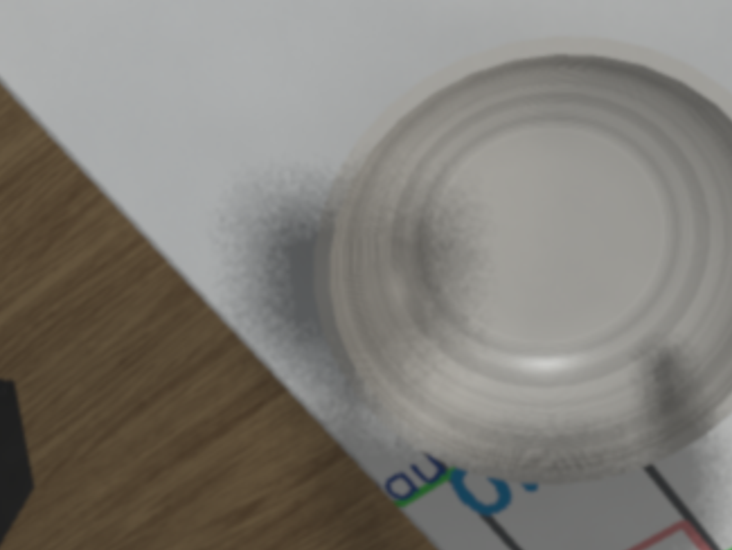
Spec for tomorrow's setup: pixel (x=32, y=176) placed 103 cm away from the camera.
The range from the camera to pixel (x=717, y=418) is 20 cm.
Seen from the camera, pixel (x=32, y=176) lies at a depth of 120 cm.
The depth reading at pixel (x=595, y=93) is 19 cm.
